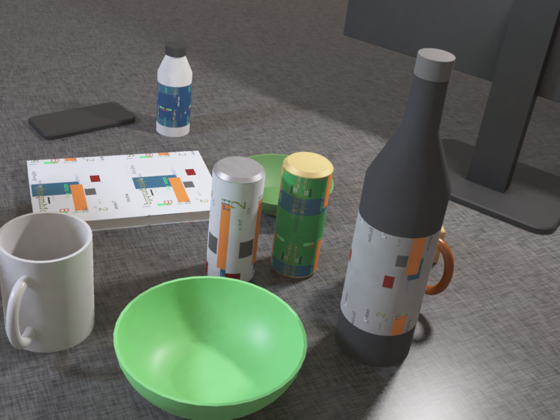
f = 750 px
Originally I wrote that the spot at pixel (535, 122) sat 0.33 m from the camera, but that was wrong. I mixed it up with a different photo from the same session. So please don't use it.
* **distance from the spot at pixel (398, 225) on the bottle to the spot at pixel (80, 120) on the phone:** 0.61 m
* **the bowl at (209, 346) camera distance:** 0.72 m
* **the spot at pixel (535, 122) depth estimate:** 1.29 m
